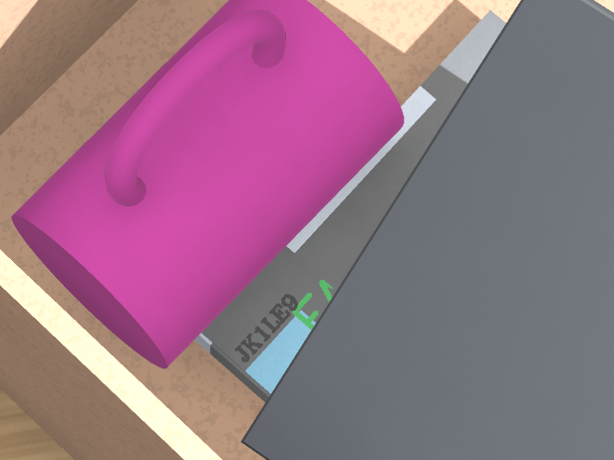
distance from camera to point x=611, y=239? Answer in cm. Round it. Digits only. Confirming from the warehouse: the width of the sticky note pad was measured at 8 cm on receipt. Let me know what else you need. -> 70
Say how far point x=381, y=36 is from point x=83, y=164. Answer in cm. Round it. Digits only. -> 13
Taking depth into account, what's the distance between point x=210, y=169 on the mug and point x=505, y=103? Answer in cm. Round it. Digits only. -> 16
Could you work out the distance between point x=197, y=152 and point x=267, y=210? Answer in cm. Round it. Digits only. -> 3
